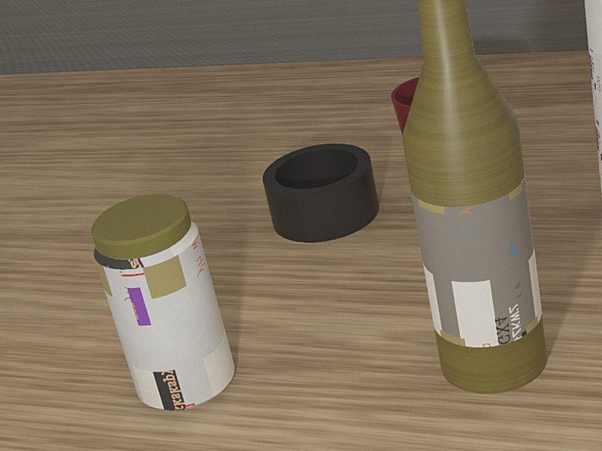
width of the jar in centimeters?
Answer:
7.4 centimeters
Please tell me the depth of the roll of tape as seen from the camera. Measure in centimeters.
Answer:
108 centimeters
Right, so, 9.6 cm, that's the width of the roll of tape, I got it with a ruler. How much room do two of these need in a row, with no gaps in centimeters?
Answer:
19.2 centimeters
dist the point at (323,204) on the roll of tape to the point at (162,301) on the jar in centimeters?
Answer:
25.2 centimeters
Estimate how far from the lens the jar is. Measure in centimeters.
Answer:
86.7 centimeters
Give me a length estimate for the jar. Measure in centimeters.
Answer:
15.8 centimeters
